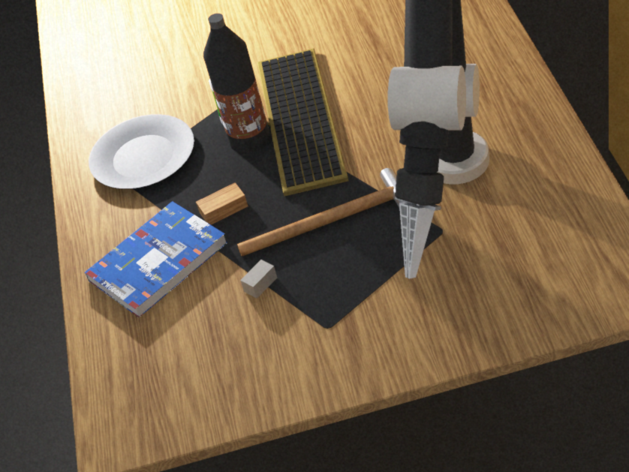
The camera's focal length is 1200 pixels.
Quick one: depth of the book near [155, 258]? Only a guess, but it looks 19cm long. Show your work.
True span ≈ 23.5 cm
Edge pixels: (110, 296), (201, 219)
Span in the image = √((201 − 110)² + (296 − 219)²) = 119 px
Depth = focal length × true span / span in the image = 1200 × 23.5 / 119 = 237.0 cm
